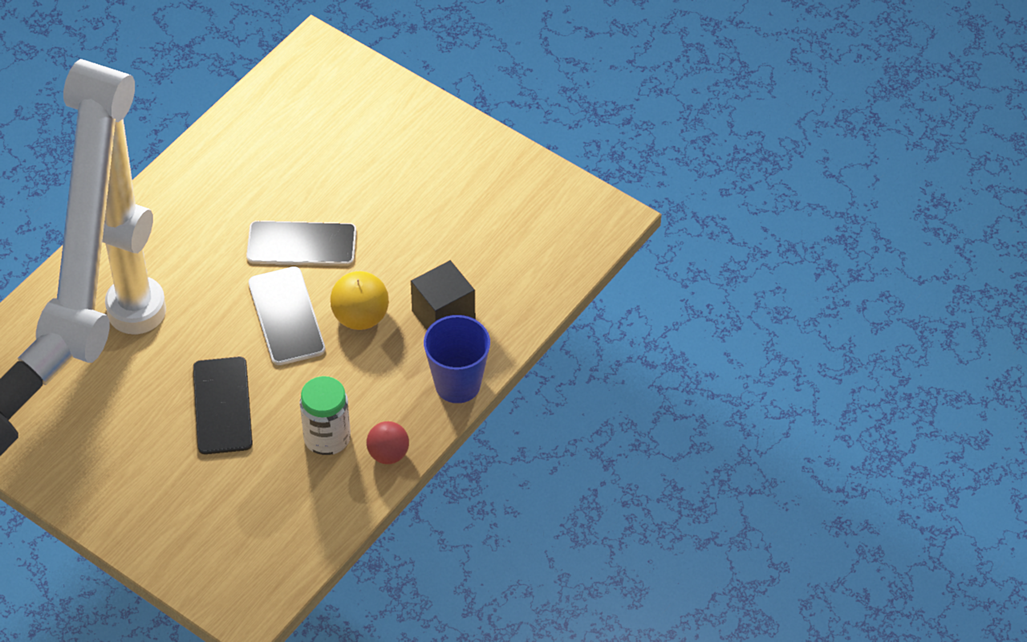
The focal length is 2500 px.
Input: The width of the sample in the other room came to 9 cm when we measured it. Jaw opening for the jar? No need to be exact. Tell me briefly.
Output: roughly 6 cm
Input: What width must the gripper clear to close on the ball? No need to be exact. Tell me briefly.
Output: Somewhere near 5 cm.
